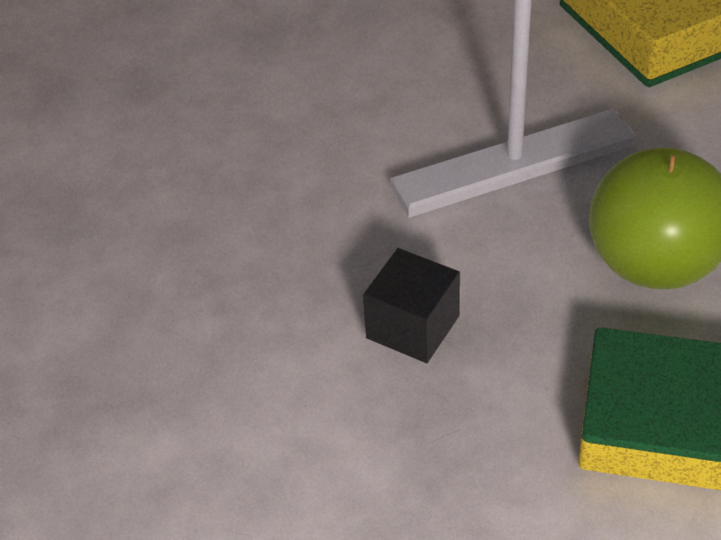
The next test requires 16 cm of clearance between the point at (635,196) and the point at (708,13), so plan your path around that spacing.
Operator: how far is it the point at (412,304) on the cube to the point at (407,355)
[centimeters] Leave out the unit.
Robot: 3.9
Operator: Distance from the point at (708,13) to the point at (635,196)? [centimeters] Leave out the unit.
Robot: 21.9
